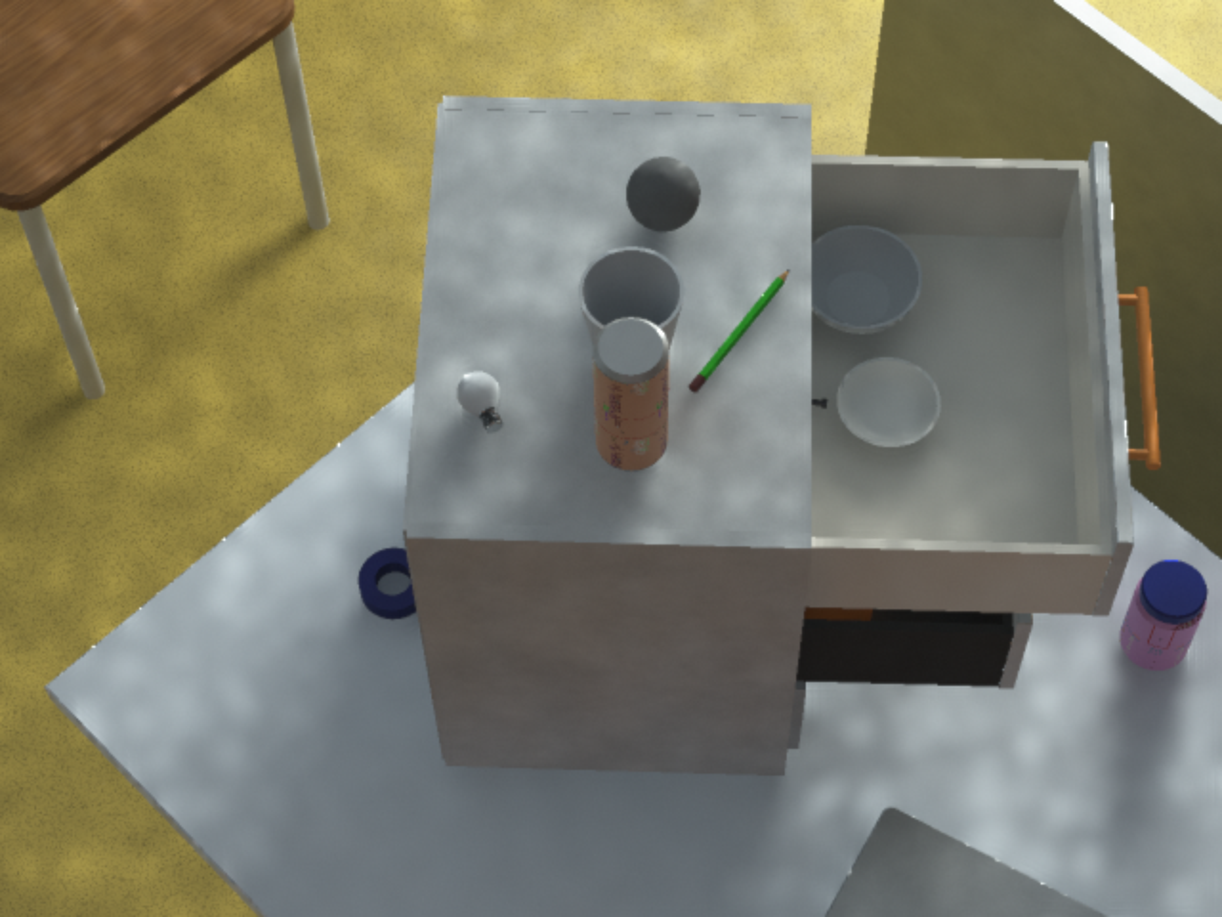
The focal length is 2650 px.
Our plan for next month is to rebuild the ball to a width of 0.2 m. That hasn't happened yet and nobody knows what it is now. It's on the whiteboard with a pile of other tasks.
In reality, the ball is 0.05 m wide.
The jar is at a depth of 2.23 m.
